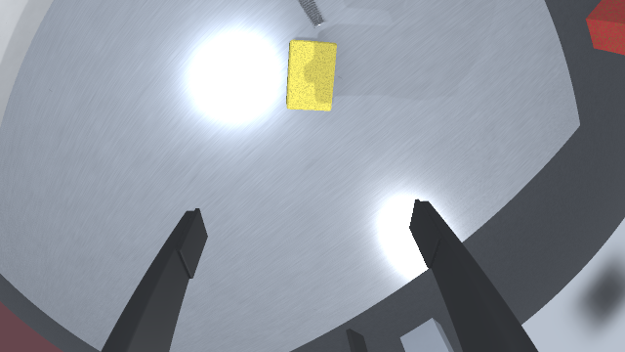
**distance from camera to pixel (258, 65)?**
14.4 inches

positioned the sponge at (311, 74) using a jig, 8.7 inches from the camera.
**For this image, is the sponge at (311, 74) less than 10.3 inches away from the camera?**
yes

